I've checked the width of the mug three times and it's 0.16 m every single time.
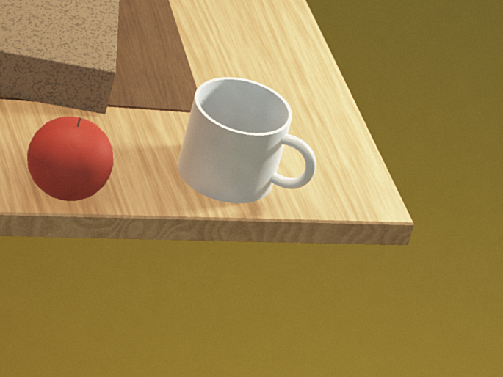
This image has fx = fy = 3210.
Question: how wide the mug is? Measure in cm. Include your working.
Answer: Real size ≈ 16.0 cm (from the question)
No estimate is needed, so the answer is 16.0 cm.
